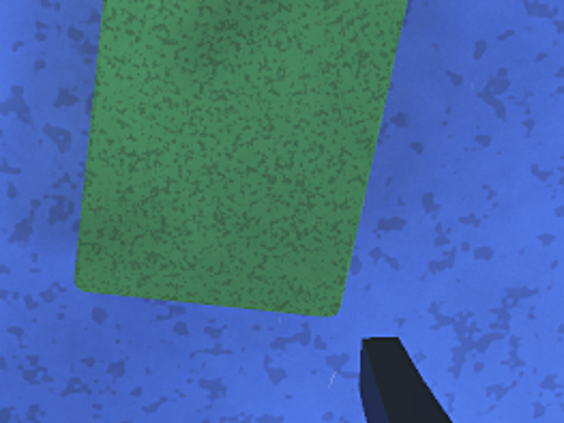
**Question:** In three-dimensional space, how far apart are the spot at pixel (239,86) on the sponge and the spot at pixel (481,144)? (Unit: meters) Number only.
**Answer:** 0.082

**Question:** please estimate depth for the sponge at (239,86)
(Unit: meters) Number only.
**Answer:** 0.174

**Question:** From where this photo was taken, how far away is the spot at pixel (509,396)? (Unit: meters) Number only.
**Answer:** 0.259

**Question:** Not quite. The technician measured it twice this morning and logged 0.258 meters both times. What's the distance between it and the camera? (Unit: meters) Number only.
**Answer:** 0.258

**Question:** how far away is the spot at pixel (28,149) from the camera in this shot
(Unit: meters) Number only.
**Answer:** 0.205

